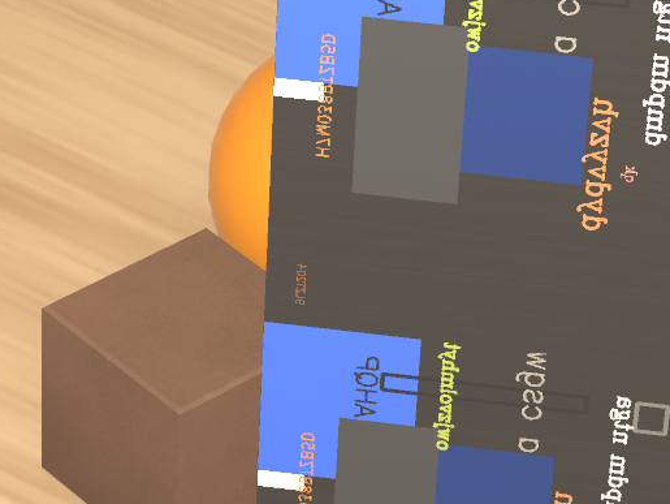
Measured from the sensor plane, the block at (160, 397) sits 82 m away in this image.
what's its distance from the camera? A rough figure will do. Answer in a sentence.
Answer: Roughly 82 cm. The 82 m figure must have the wrong number or unit.
